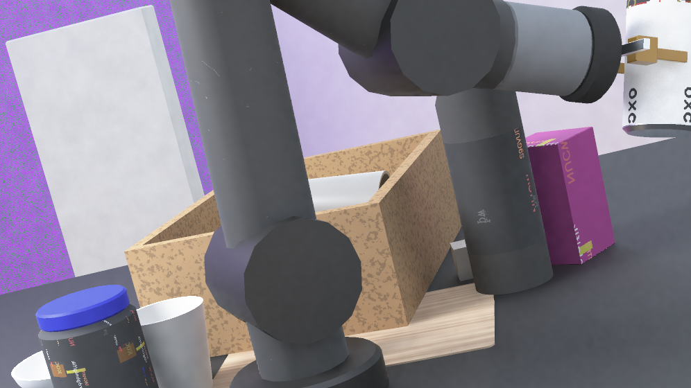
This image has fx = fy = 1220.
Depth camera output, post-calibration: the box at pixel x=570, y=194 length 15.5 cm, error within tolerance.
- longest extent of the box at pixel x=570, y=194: 15.5 cm
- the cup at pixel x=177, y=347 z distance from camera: 125.4 cm
